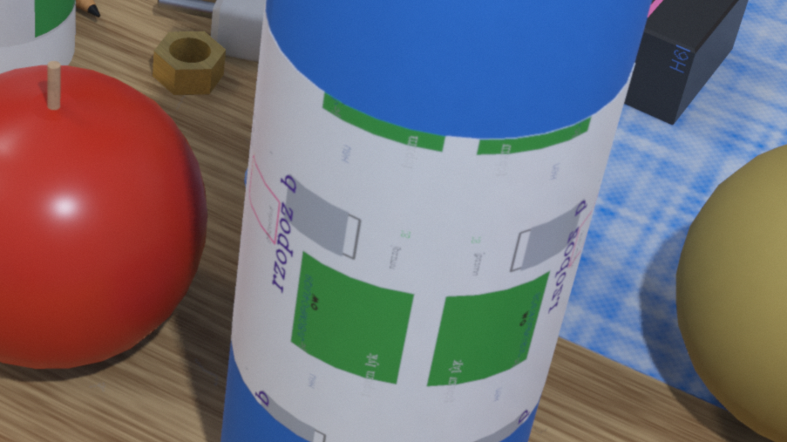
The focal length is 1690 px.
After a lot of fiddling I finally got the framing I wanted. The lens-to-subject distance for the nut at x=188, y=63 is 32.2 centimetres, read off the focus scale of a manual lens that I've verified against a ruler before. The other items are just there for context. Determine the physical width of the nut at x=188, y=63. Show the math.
Distance ≈ 32.2 cm, as given
Endpoints: (153, 63), (224, 63)
Apparent size = 224 − 153 = 71 px
Physical size = distance × apparent size ÷ focal length = 32.2 × 71 ÷ 1690 = 1.4 cm
